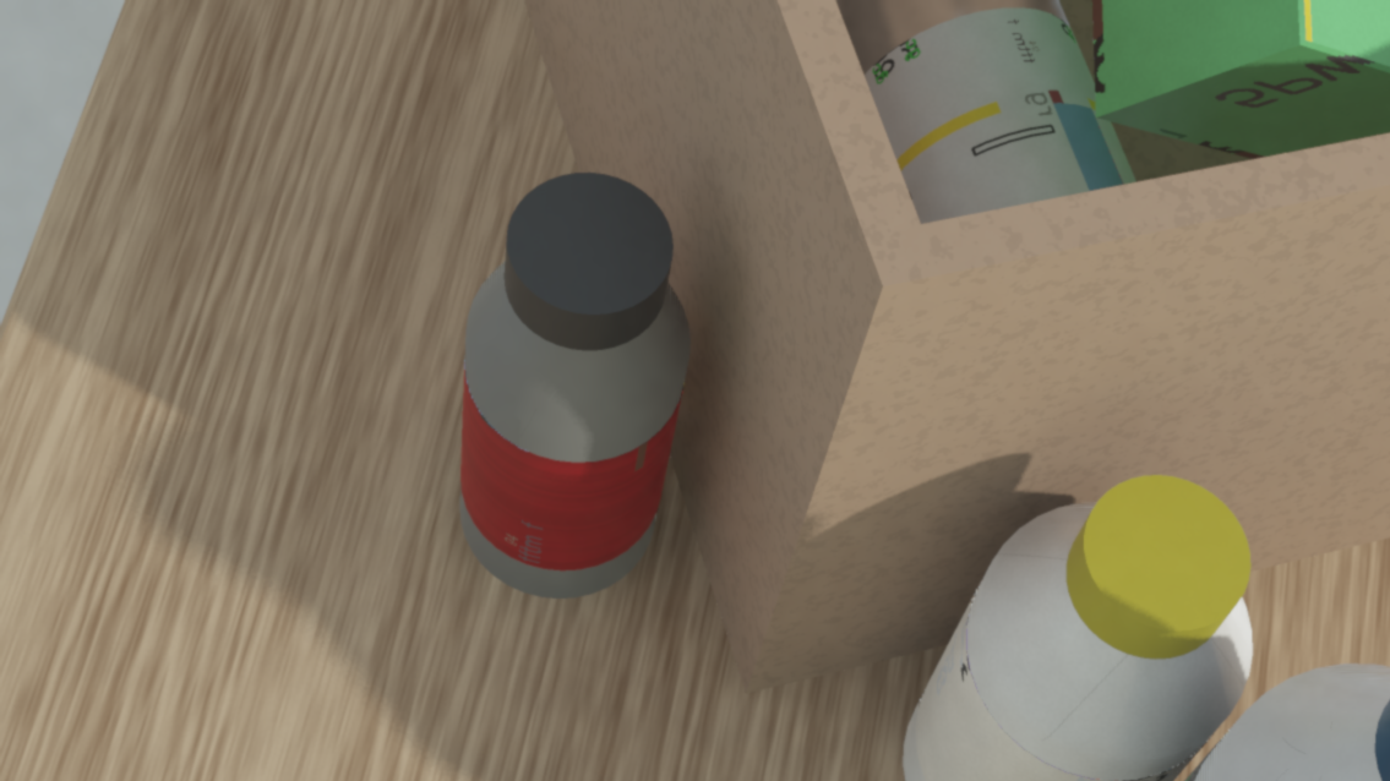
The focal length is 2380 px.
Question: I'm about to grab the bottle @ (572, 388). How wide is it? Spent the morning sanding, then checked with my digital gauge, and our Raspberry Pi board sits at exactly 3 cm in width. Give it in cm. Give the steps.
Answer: Distance from the camera ≈ 45.4 cm
Edges: (464, 380), (682, 390)
Size in pixels = √((682 - 464)² + (390 - 380)²) = 218 px
Actual size = distance from the camera × size in pixels / focal length = 45.4 × 218 / 2380 = 4.2 cm
